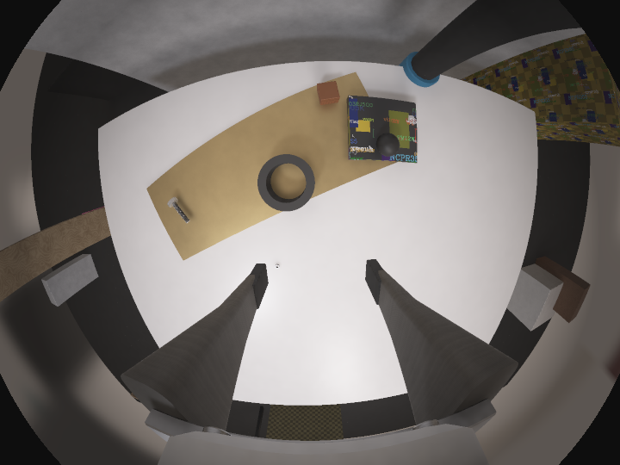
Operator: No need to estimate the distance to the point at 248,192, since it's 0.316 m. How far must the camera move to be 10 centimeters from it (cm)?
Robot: 21.6 centimeters.
